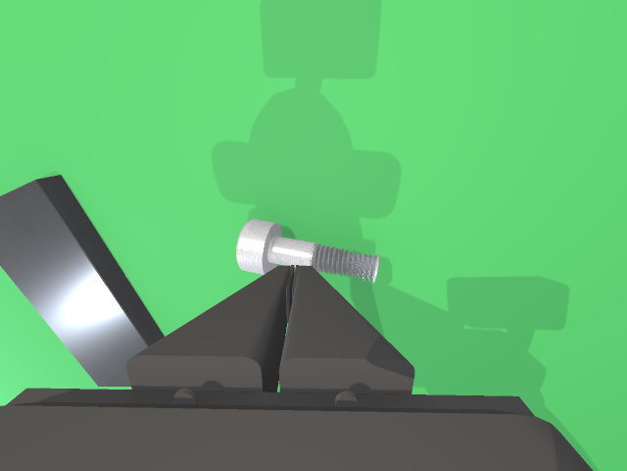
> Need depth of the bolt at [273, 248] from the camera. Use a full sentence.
The depth of the bolt at [273, 248] is 18cm.
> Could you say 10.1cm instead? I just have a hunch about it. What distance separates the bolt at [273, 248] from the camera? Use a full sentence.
Measured from the camera, the bolt at [273, 248] is 18cm away.
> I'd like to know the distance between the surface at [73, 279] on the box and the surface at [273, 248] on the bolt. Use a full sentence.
In the real scene, the surface at [73, 279] on the box and the surface at [273, 248] on the bolt are separated by 22.3cm, point to point.
